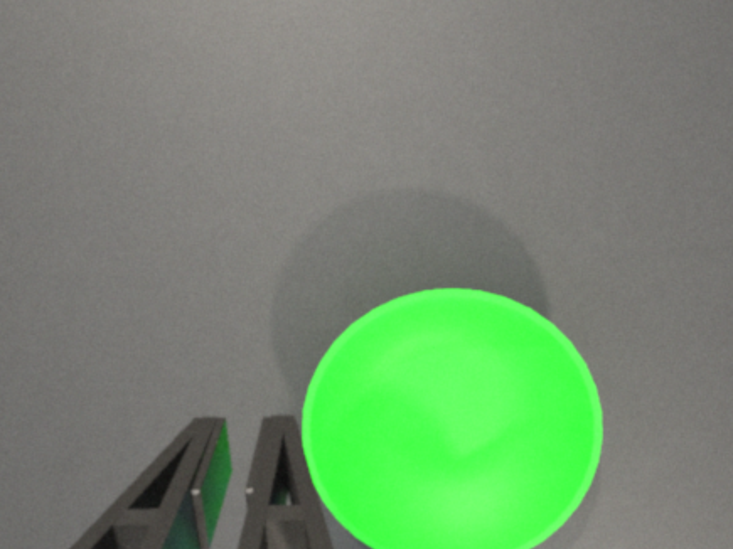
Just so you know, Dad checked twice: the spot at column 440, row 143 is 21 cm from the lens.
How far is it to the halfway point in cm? 10.5 cm
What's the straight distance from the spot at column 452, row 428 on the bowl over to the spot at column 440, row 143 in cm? about 11.2 cm
